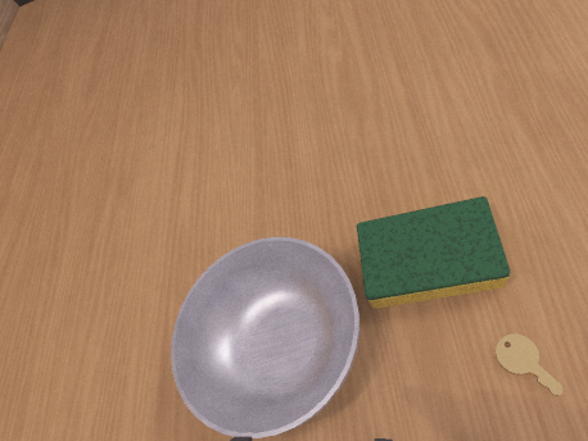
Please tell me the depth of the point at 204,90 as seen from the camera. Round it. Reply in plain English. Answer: Estimated at 52 cm.
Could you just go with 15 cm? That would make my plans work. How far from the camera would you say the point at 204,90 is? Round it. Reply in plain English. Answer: The depth is 52 cm.
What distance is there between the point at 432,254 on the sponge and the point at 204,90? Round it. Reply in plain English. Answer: Around 37 cm.
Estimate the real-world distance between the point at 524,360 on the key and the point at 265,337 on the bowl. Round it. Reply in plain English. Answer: Around 19 cm.
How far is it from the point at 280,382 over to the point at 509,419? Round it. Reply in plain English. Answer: Approximately 16 cm.
